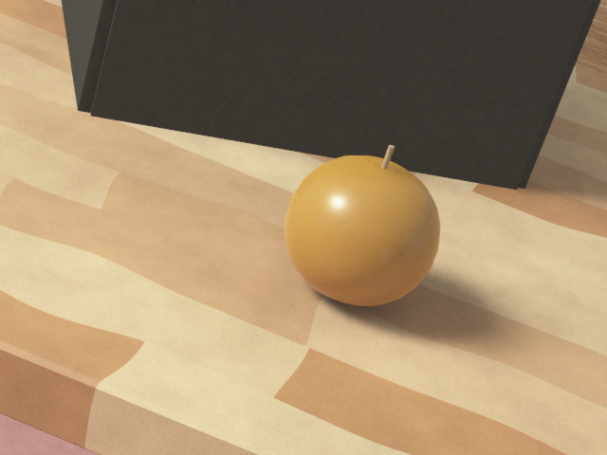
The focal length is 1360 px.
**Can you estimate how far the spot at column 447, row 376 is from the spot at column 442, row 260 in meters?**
I get 0.104m.

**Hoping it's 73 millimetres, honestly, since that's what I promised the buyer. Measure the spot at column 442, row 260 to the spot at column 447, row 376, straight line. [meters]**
0.104m or so.

